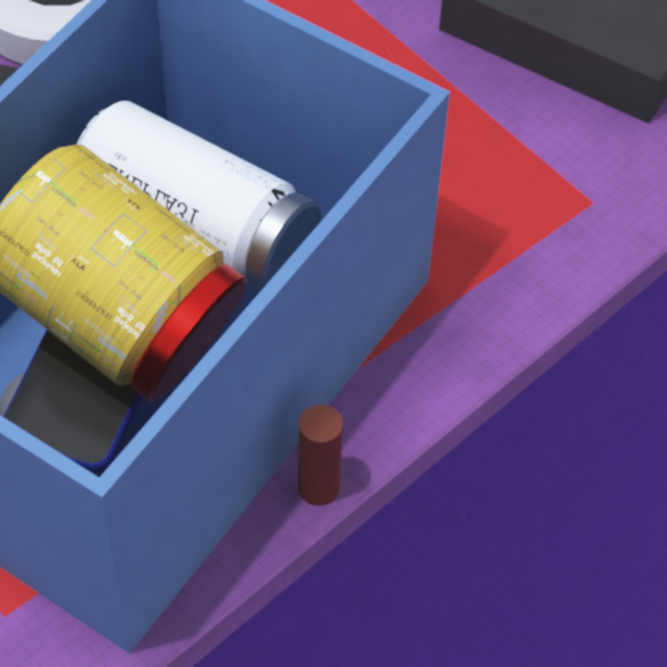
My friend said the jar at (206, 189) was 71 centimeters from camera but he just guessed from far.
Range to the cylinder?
approximately 93 centimeters
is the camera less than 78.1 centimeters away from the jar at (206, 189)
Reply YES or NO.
NO
